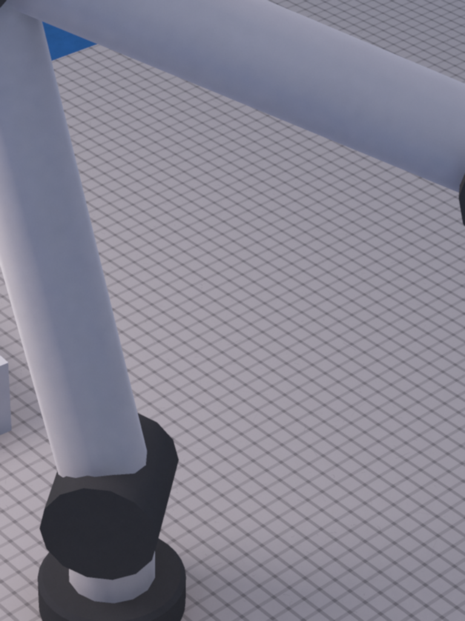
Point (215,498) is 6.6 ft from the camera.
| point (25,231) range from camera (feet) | 5.2 |
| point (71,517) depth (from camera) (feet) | 5.7 |
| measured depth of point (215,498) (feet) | 6.6 |
